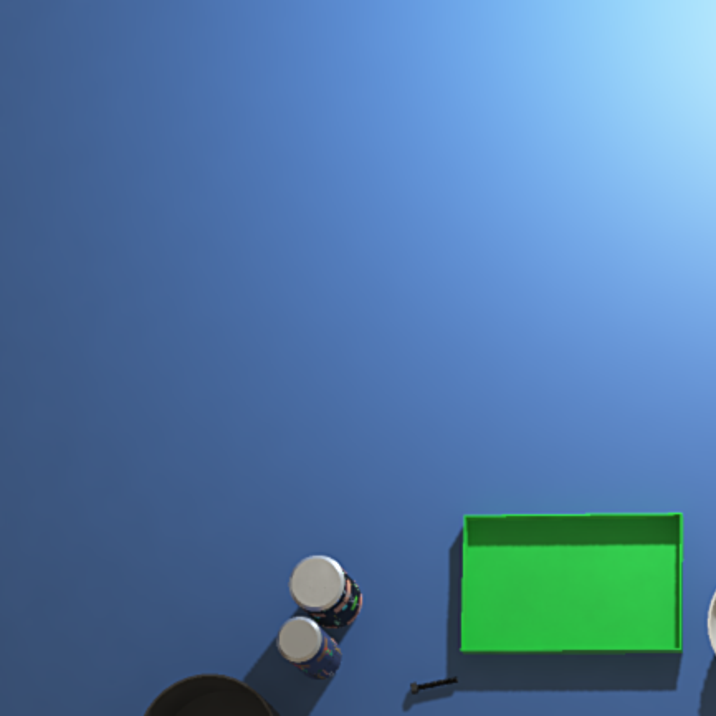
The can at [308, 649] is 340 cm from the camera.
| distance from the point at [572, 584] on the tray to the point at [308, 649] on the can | 32 cm |
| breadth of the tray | 16 cm |
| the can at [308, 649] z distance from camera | 340 cm |
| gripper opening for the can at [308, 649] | 5 cm |
